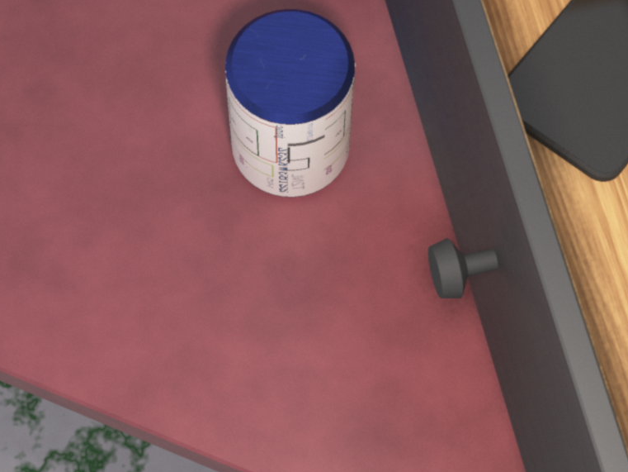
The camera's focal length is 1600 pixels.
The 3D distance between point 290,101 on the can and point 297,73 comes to 0.02 meters.
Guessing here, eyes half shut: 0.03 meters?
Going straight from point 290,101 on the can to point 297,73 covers 0.02 meters.
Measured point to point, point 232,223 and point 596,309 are 0.28 meters apart.
